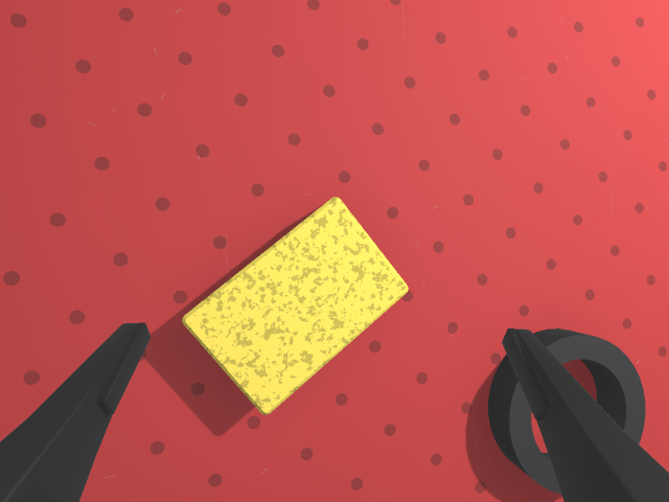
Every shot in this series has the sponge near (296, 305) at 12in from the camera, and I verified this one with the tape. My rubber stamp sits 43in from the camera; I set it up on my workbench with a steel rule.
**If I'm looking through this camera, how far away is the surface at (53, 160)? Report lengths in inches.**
The depth is 12in.

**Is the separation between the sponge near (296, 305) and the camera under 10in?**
no

